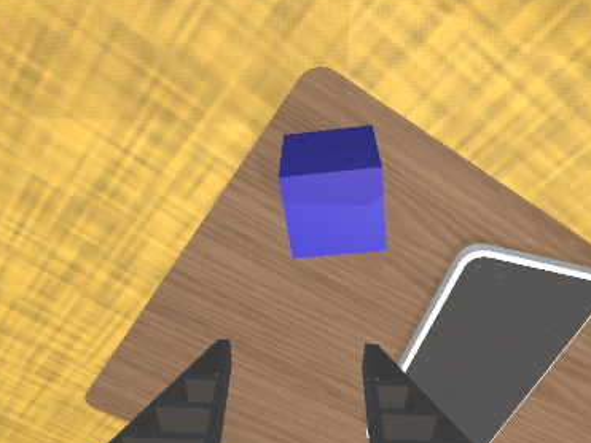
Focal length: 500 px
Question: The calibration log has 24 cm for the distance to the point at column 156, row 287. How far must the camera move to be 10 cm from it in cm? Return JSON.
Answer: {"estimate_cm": 14}

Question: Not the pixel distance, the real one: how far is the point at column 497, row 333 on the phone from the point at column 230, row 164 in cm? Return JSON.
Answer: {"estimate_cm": 14.7}

